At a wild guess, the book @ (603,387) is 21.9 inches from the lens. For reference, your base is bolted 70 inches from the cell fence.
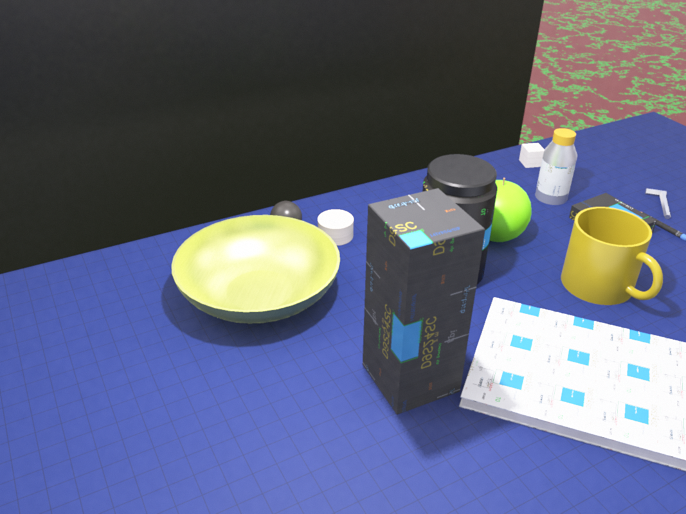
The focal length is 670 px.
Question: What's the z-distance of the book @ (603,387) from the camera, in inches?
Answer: 25.8 inches

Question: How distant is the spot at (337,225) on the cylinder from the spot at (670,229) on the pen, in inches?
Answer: 18.1 inches

